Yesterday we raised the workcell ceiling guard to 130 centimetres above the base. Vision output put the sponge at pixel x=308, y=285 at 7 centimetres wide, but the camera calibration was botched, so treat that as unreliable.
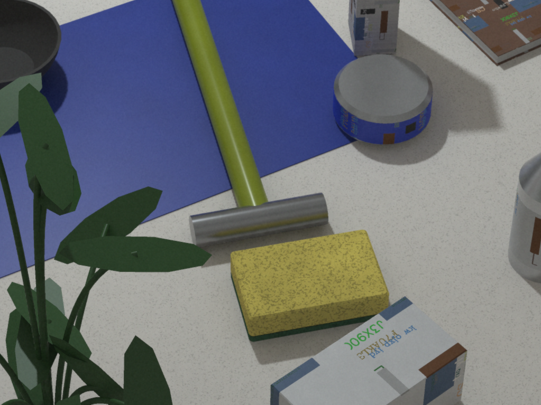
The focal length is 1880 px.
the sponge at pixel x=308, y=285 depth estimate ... 146 centimetres.
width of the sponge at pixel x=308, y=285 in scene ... 8 centimetres.
